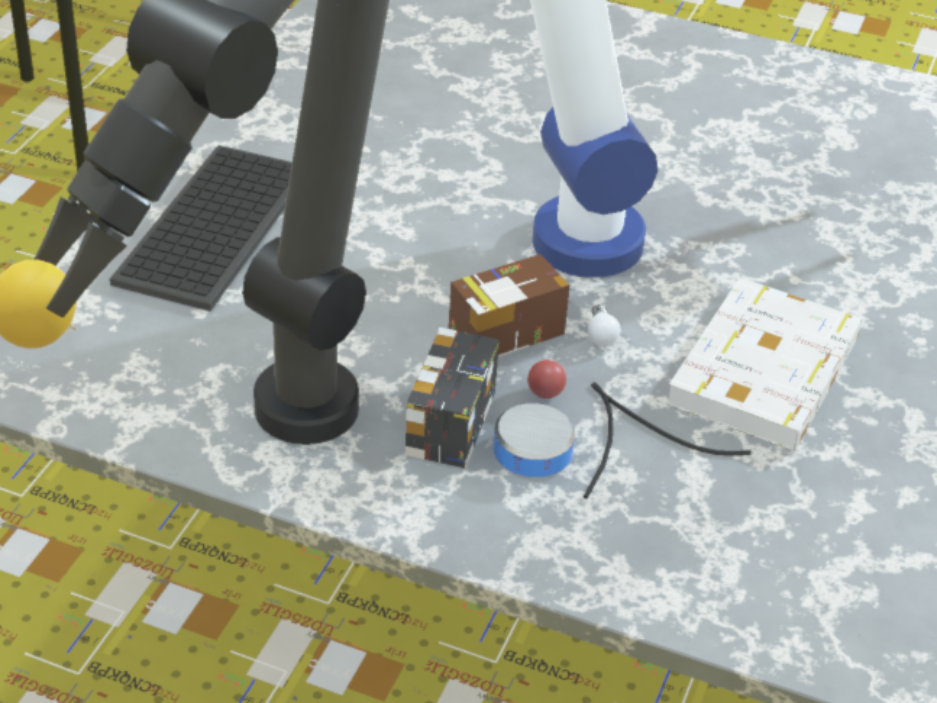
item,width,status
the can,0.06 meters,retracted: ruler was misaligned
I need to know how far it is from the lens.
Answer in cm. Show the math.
Real span ≈ 8.3 cm
Endpoints: (494, 440), (574, 440)
Span in the image = 574 - 494 = 80 px
Focal length ≈ 1730 px
Depth = focal length * real span / span in the image = 1730 * 8.3 / 80 = 179.5 cm
